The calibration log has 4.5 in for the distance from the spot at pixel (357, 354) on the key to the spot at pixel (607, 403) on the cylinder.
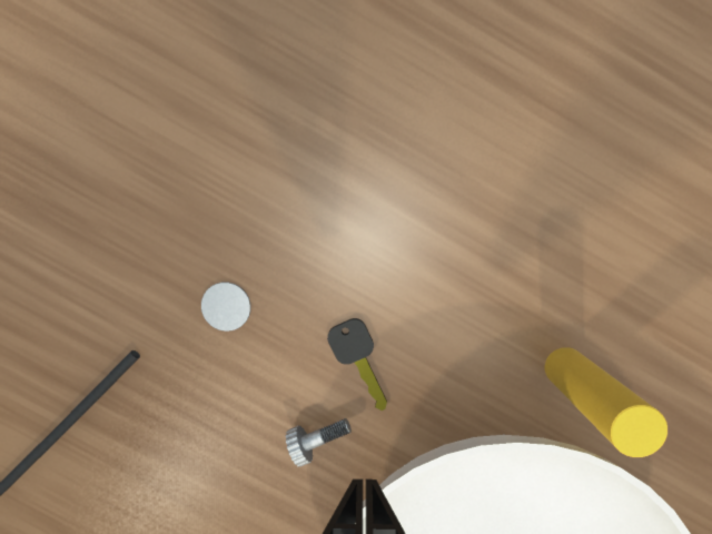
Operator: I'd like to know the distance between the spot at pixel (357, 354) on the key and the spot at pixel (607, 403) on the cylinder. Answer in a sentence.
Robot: The vector from the spot at pixel (357, 354) on the key to the spot at pixel (607, 403) on the cylinder has a length of 4.5 in.
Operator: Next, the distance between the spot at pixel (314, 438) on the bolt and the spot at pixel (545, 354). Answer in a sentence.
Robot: Measured point to point, the spot at pixel (314, 438) on the bolt and the spot at pixel (545, 354) are 5 in apart.
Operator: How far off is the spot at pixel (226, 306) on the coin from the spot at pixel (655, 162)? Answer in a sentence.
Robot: Going straight from the spot at pixel (226, 306) on the coin to the spot at pixel (655, 162) covers 8.8 in.
